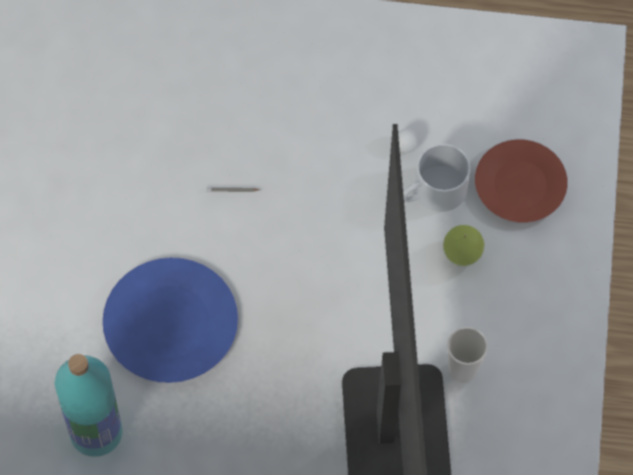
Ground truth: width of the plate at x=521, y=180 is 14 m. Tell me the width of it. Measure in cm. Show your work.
14 m can't be right, so I'll go by the picture.
Distance ≈ 368.1 cm
Endpoints: (475, 181), (567, 181)
Size in the image = 567 − 475 = 92 px
Focal length ≈ 2110 px
True size = distance × size in the image ÷ focal length = 368.1 × 92 ÷ 2110 = 16.0 cm
